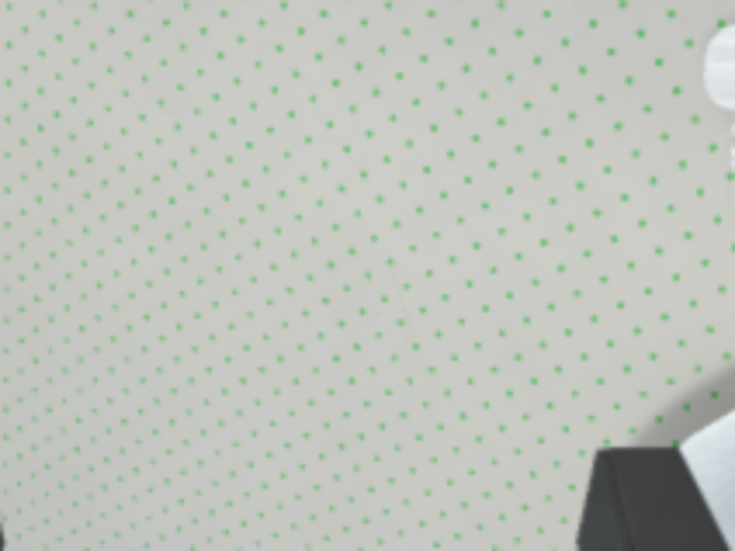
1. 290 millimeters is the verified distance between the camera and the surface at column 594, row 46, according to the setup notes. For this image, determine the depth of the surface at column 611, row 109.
About 293 millimeters
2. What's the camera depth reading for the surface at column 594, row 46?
290 millimeters
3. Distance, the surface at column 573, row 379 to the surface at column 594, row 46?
About 78 millimeters
